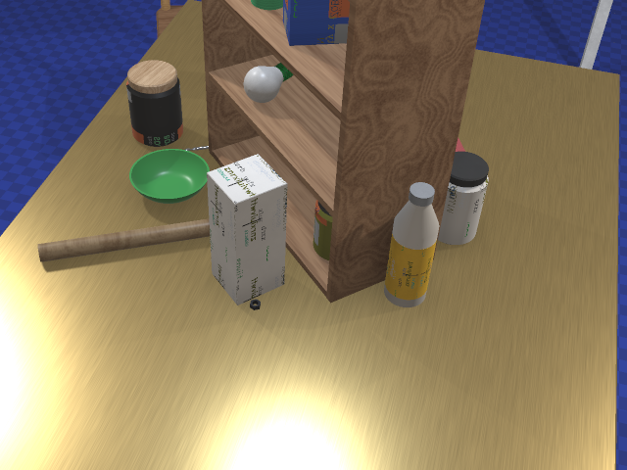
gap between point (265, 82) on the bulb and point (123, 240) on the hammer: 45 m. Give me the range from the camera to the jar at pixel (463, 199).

1.161 m.

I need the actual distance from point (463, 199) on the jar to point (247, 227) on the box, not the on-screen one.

0.31 m.

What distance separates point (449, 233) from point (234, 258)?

0.322 m.

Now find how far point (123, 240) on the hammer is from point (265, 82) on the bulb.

That 45 m doesn't fit this picture. I'd estimate 0.289 m.

